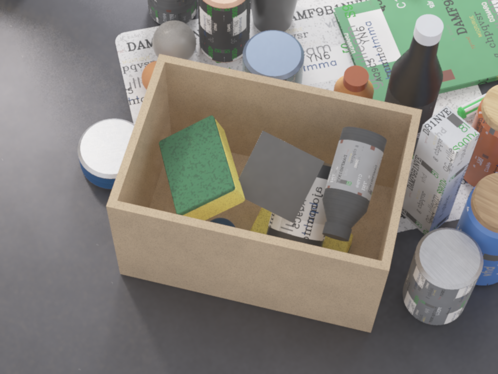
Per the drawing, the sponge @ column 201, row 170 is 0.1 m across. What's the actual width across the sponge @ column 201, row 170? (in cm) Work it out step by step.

True size ≈ 10.0 cm (given)
So the width is 10.0 cm.
